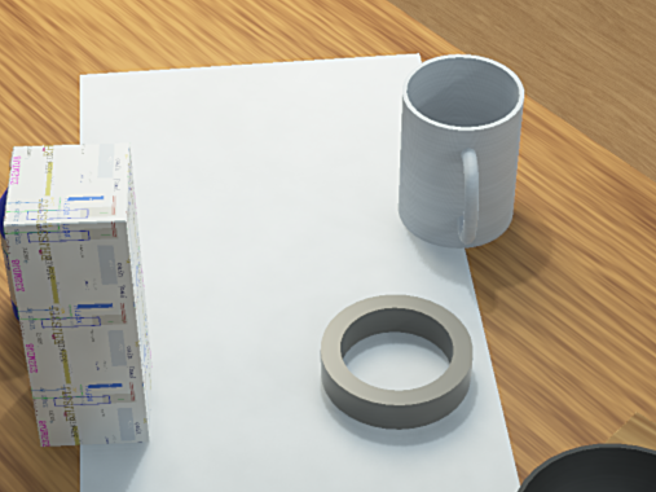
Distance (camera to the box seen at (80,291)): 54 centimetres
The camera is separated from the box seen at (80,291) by 54 centimetres.
